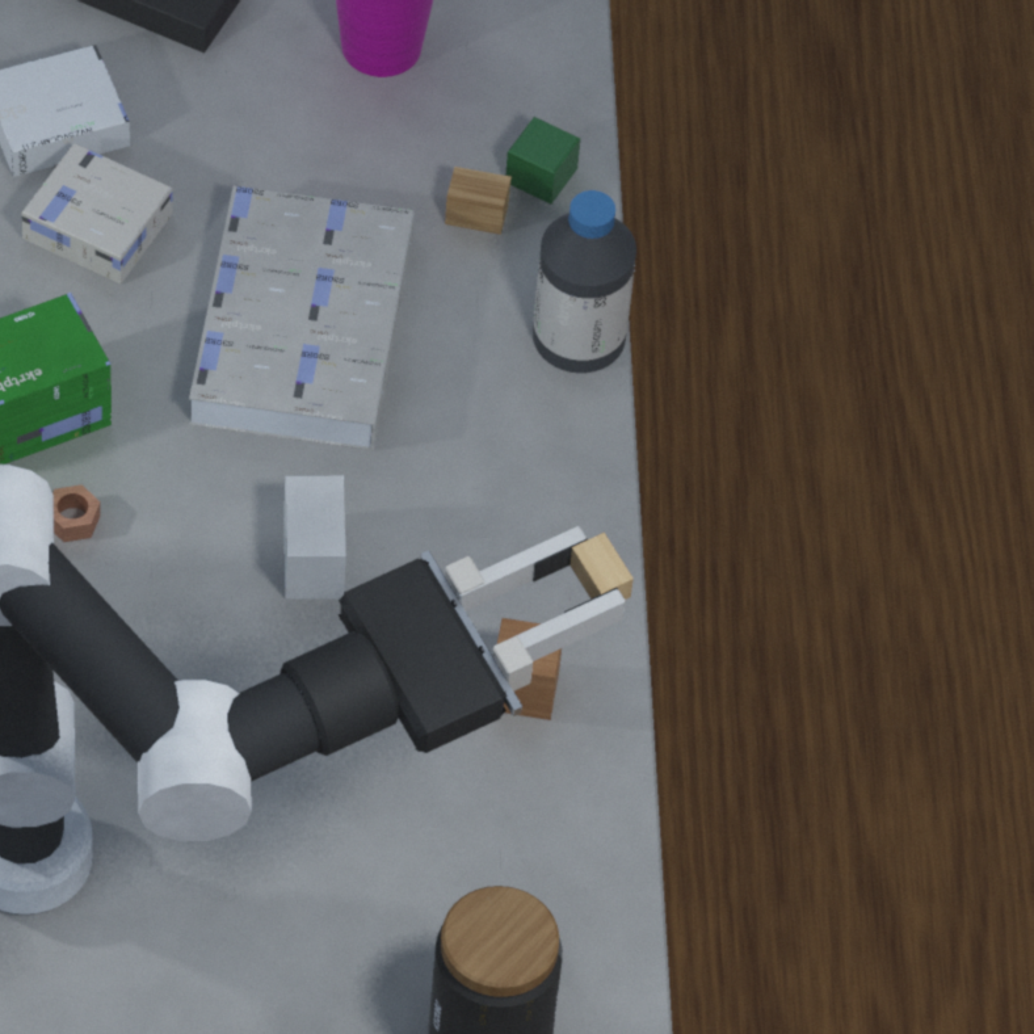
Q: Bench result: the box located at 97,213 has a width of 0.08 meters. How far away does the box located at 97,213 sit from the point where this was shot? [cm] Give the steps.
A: True size: about 8.0 cm (from the question)
Edges: (41, 187), (153, 239)
Size in the image = sqrt((153 - 41)^2 + (239 - 187)^2) = 123 px
Focal length: about 5560 px
Depth = focal length * true size / size in the image = 5560 * 8.0 / 123 = 361.6 cm
